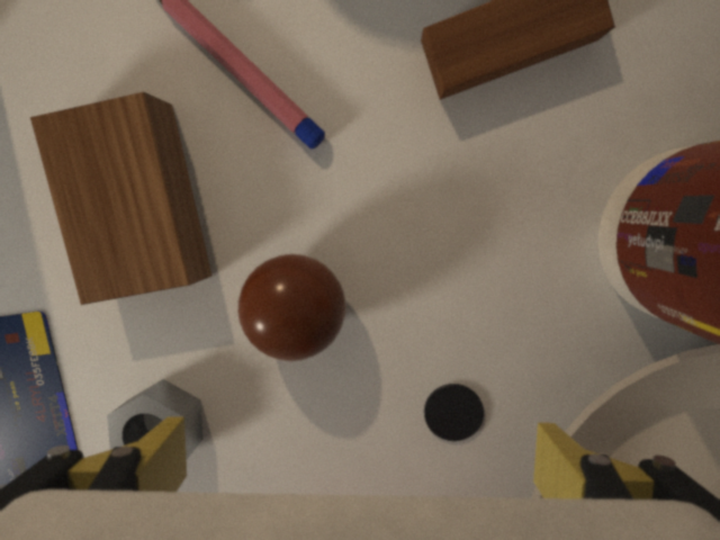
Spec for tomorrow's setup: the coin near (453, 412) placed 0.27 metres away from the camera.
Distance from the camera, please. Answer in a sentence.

The coin near (453, 412) has a depth from the camera of 0.195 metres.

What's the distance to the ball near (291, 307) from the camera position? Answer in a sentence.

In camera coordinates, the ball near (291, 307) has a depth of 0.155 metres.

